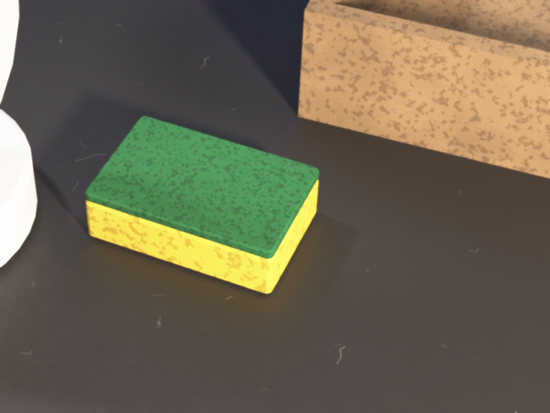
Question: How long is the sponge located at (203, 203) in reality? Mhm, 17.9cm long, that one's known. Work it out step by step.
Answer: Real size ~ 17.9 cm, as given
So the length is 17.9 cm.
